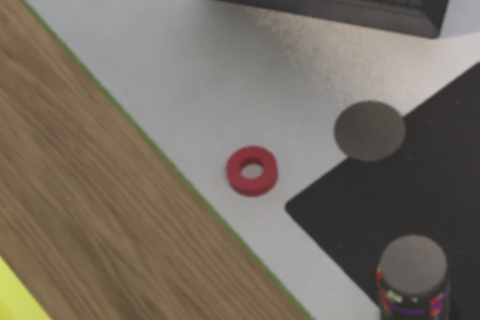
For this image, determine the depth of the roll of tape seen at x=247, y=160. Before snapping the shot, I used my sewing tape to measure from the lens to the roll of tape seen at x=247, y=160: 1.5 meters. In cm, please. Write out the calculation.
Distance ≈ 150.0 cm (from the question)
So the depth is 150.0 cm.
